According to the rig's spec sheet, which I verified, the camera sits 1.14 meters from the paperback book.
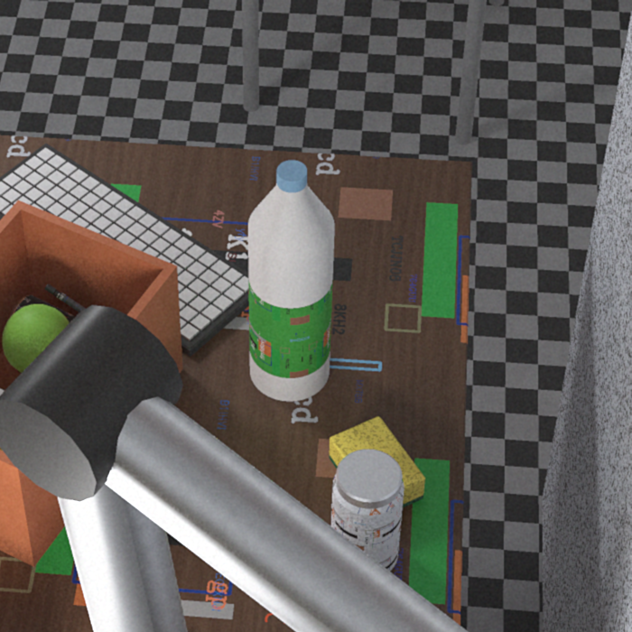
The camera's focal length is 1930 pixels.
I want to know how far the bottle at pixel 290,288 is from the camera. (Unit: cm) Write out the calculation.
Actual span ≈ 8.7 cm
Endpoints: (248, 280), (332, 280)
Span in the image = 332 - 248 = 84 px
Distance = focal length × actual span / span in the image = 1930 × 8.7 / 84 = 199.9 cm
